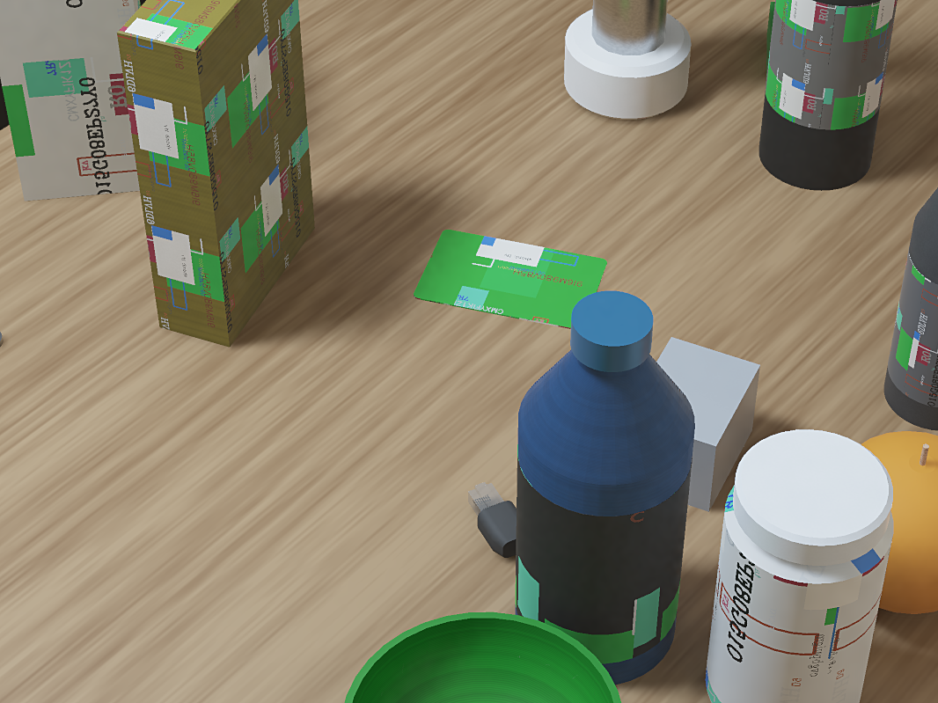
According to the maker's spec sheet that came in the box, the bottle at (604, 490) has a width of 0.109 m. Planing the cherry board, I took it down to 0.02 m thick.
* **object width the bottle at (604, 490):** 0.109 m
